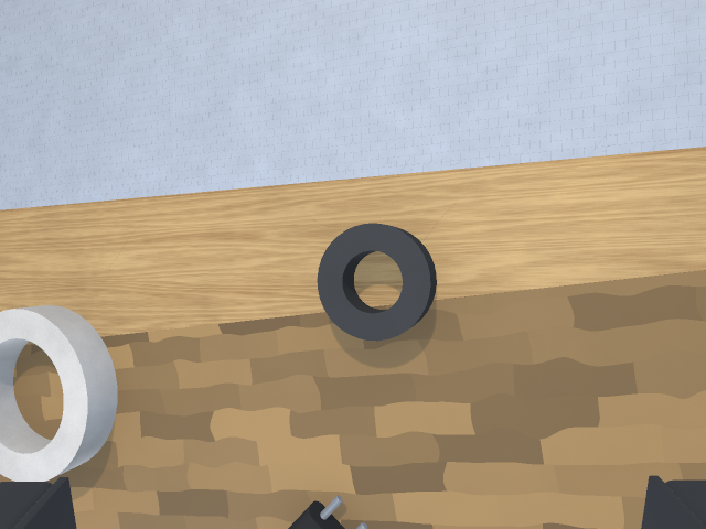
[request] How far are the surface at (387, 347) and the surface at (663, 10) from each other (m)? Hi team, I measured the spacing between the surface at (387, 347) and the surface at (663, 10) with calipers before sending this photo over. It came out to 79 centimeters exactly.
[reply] 0.79m
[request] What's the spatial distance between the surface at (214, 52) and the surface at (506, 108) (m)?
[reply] about 0.593m
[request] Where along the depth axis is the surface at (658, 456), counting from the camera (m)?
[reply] about 0.226m
